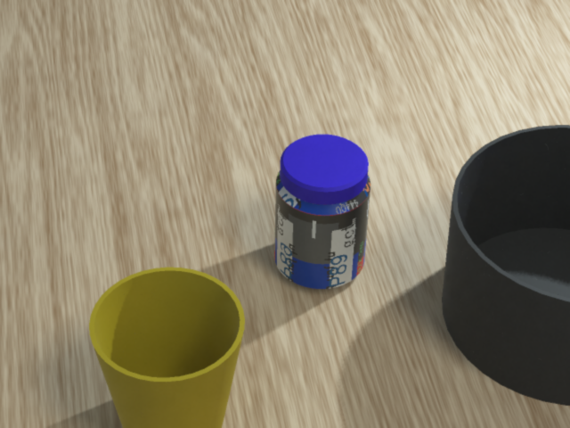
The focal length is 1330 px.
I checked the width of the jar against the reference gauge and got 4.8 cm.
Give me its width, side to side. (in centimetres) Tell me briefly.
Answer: The physical width of the jar comes out to 4.8 cm.
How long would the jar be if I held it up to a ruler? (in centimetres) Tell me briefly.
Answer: The true length of the jar, not its pixel size, is 8.2 cm.
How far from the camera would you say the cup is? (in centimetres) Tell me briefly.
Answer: The depth of the cup is 65.2 cm.
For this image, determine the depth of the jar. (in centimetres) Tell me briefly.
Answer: The range from the camera to the jar is 67.4 cm.
